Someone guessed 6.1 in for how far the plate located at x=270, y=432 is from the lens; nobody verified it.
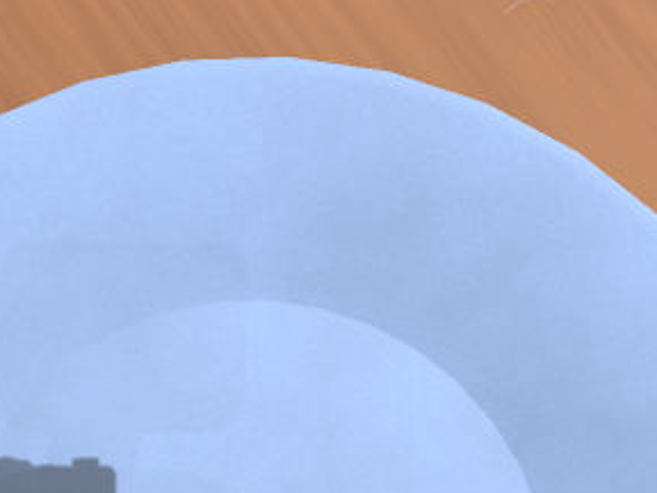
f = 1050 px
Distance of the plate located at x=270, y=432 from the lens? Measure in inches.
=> 7.8 in
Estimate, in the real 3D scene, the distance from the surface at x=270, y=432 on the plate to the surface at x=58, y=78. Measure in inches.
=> 3.1 in
